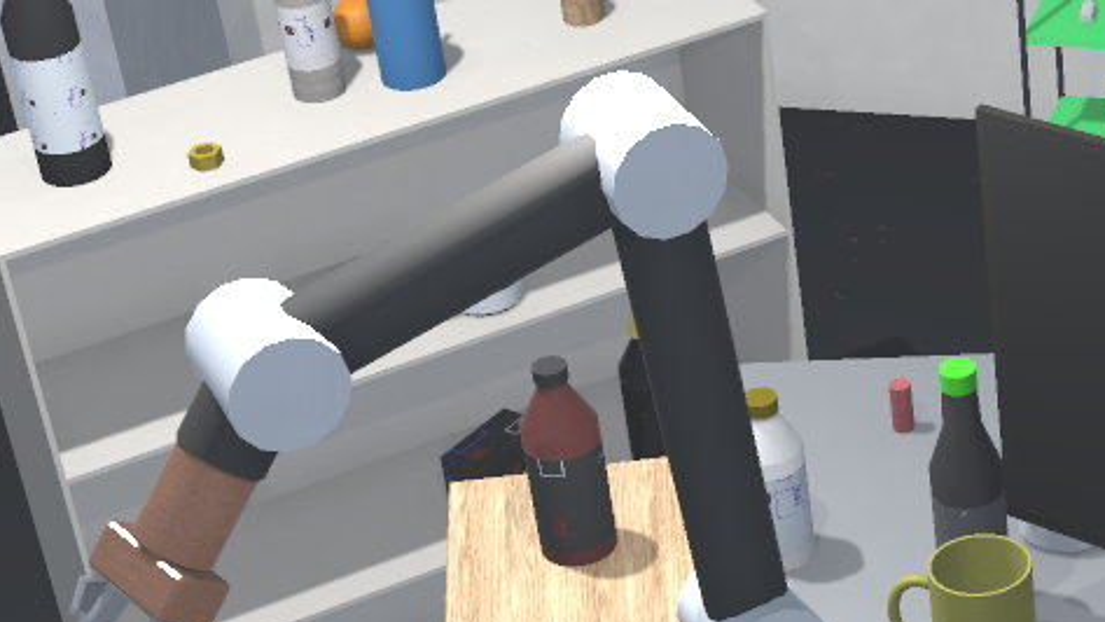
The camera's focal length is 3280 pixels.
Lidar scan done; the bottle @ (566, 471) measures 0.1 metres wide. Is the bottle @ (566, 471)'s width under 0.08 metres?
no
